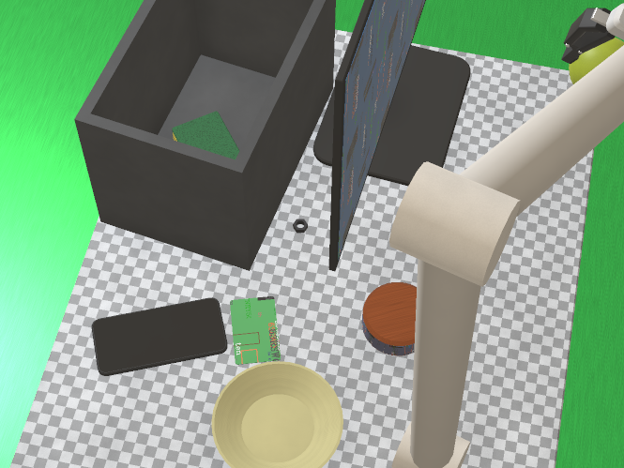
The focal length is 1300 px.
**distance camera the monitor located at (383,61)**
Around 57.3 inches

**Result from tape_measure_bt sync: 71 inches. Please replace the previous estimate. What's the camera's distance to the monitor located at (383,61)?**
71 inches

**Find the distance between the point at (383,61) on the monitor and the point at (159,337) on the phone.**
Around 20.5 inches

